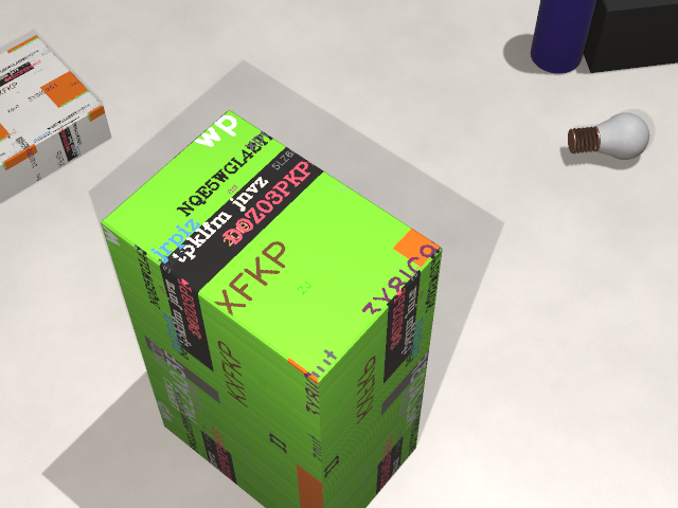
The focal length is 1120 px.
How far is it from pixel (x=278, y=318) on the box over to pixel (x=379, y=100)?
296 millimeters.
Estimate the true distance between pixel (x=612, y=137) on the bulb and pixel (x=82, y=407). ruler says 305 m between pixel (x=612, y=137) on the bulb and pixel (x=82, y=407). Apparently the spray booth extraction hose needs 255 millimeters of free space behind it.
It looks closer to 305 millimeters, so I'd double-check that 305 m.
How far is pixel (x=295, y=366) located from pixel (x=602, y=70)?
362 millimeters.
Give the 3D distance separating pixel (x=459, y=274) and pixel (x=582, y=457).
112 millimeters.
